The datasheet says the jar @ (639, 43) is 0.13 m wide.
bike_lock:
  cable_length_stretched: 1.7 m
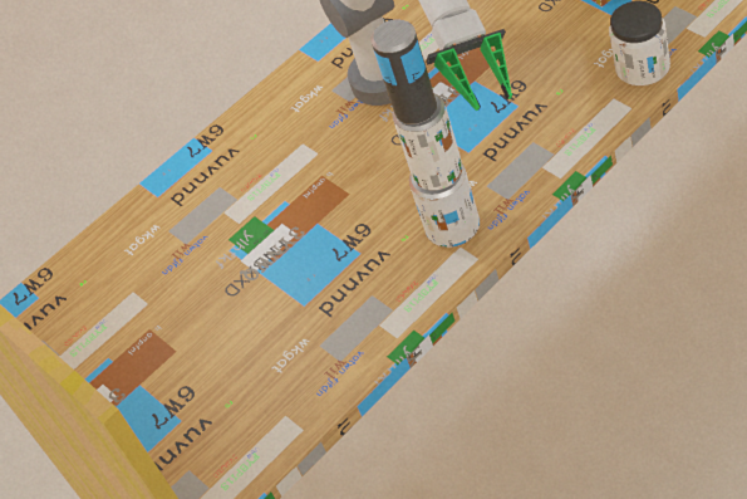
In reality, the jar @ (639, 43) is 0.13 m wide.
